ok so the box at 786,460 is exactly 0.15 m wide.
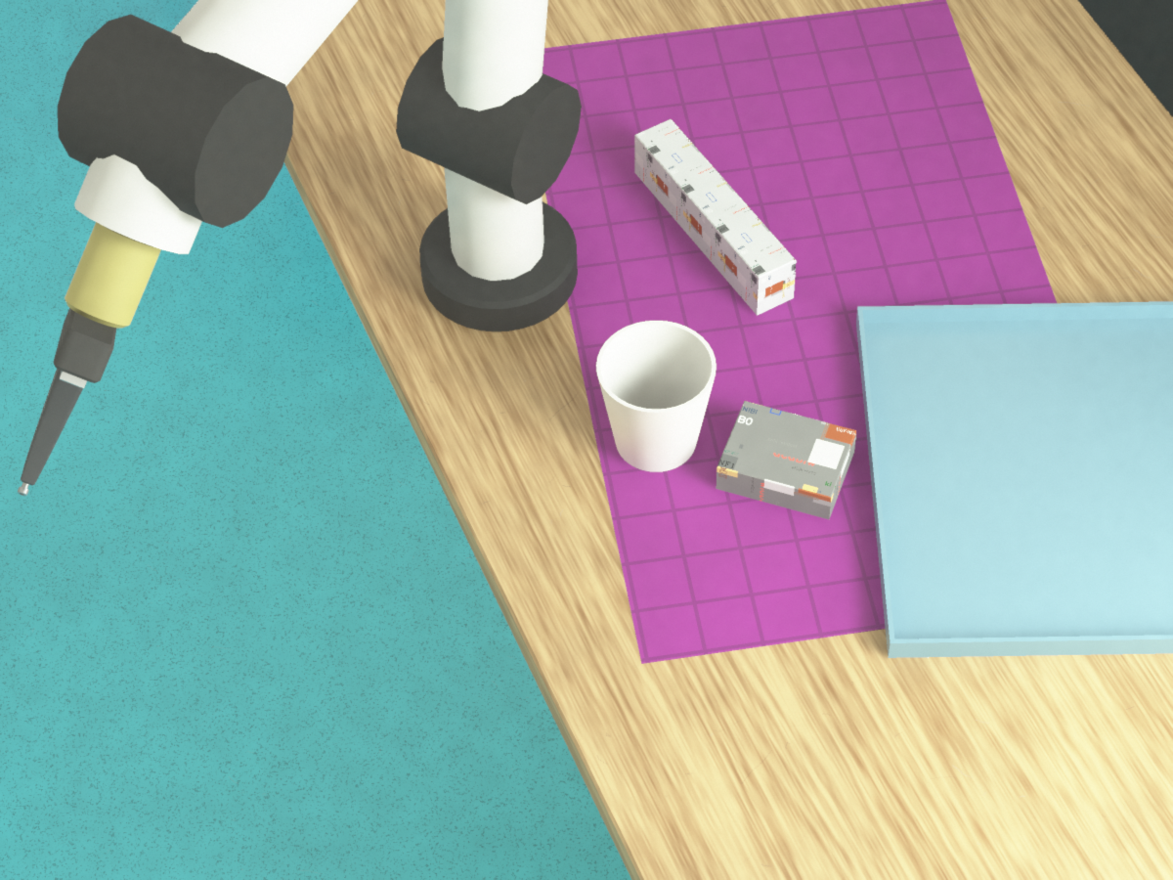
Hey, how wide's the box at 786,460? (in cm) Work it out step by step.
Real span ≈ 15.0 cm (as stated)
So the width is 15.0 cm.
